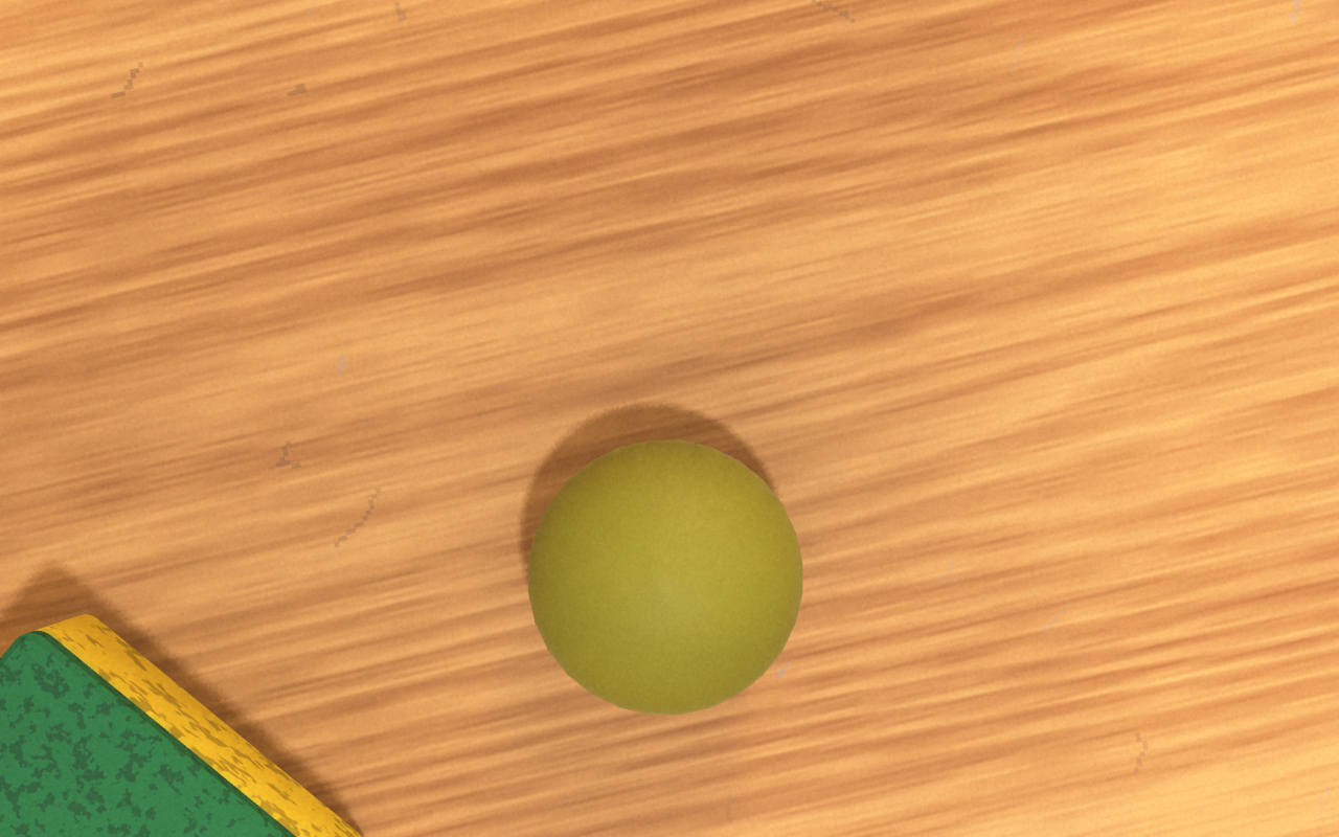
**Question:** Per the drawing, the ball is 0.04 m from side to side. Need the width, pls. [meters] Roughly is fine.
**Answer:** The stated value is 0.04 m.

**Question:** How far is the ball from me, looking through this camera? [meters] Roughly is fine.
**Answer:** The depth is 0.36 m.

